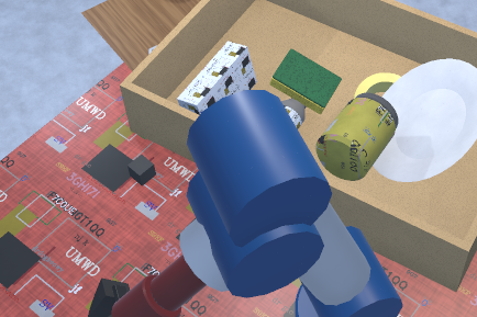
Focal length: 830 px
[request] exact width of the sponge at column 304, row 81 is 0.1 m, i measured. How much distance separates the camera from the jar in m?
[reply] 1.2 m
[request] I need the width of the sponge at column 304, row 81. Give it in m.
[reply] 0.1 m
